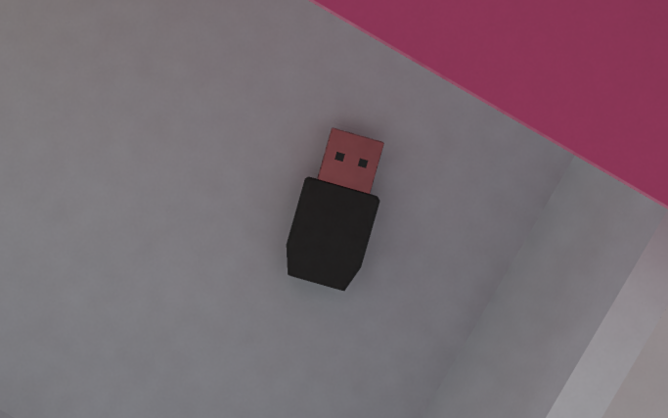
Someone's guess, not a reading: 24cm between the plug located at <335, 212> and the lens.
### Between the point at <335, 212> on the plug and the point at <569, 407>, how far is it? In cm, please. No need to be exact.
about 10cm

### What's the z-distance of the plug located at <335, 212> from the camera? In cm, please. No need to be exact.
about 38cm

